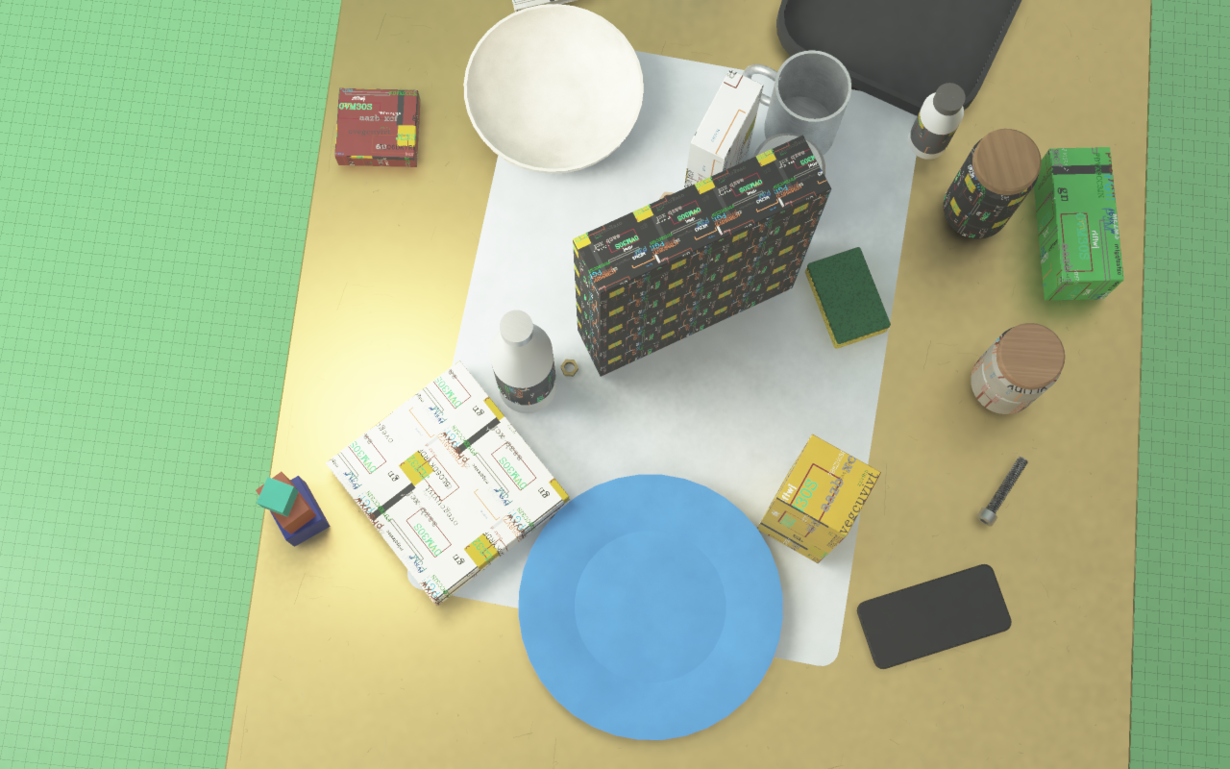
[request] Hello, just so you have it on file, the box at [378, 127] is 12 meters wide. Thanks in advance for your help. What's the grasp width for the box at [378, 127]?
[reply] I think there's been a mix-up: it looks like 0.09 meters, not 12 meters.
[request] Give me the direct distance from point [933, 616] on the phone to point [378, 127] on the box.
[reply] roughly 0.76 meters
